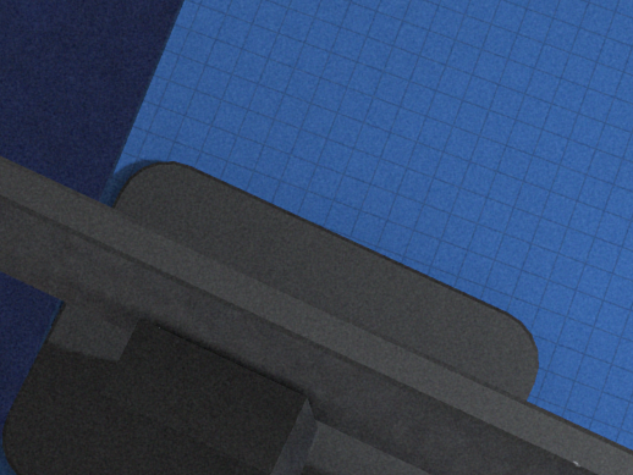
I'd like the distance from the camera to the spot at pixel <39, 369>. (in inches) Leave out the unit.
28.2
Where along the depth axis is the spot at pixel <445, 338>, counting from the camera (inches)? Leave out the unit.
28.2
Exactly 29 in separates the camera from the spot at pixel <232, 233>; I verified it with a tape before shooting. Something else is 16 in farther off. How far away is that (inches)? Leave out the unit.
45
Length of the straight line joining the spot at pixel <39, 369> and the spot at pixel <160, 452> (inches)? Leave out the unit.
2.8
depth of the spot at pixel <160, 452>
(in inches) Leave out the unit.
28.3
